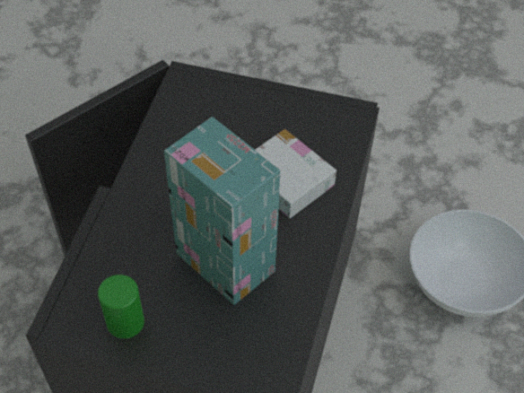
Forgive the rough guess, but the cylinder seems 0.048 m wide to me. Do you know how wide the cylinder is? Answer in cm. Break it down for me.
Depth ≈ 82.3 cm
Edge pixels: (103, 311), (140, 301)
Apparent size = √((140 − 103)² + (311 − 301)²) = 38 px
Focal length ≈ 840 px
Actual size = depth × apparent size / focal length = 82.3 × 38 / 840 = 3.7 cm
